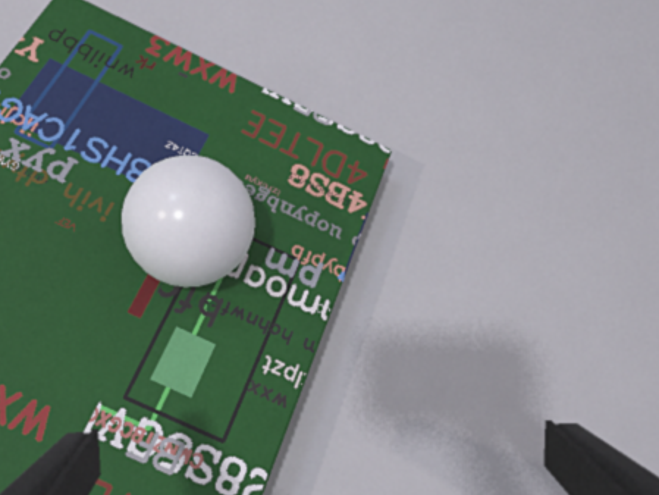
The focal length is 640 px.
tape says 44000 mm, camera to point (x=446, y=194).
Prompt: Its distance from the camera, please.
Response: That 44000 mm doesn't fit this picture. I'd estimate 266 mm.

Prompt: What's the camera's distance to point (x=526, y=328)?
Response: 253 mm

